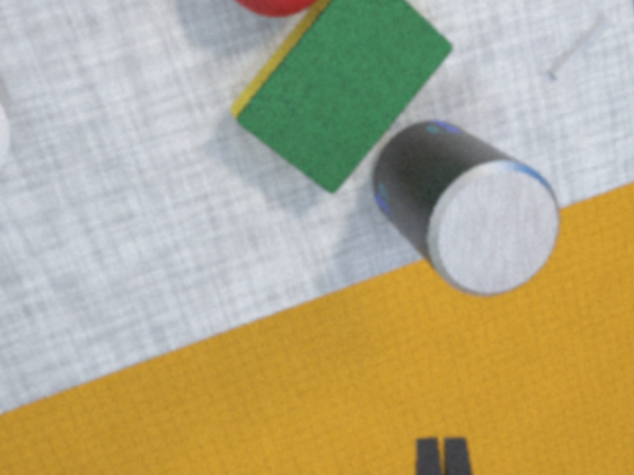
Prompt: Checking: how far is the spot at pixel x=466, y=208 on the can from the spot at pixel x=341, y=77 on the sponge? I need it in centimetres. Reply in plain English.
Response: About 10.4 cm.

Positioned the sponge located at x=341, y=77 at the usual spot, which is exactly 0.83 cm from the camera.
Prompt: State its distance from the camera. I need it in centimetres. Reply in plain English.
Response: About 44.6 cm, going by the photo. Is 0.83 cm a typo?

